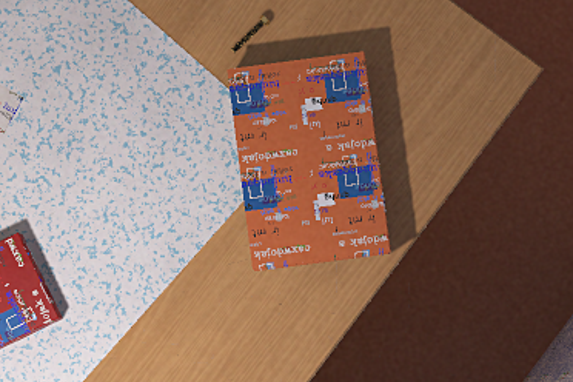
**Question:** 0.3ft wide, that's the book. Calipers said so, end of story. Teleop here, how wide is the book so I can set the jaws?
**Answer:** 0.3ft

